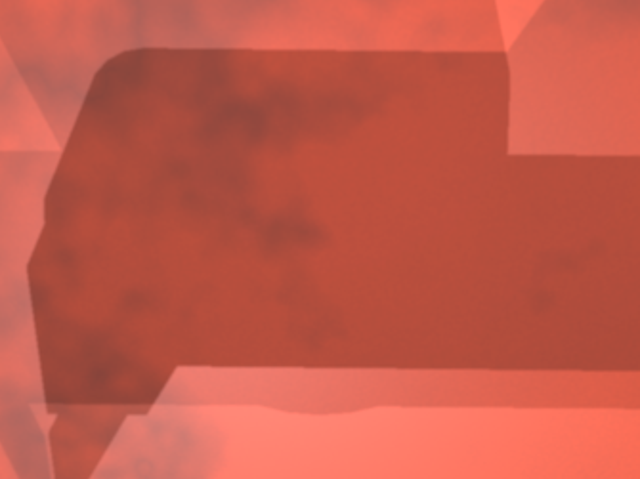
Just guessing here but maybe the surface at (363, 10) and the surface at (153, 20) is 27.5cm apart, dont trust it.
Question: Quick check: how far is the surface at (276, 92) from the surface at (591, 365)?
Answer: around 6.2cm

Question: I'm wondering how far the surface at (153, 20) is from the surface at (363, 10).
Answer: around 2.8cm

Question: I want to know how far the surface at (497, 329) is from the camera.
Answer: around 10.1cm

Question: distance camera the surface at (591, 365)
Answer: around 10.2cm

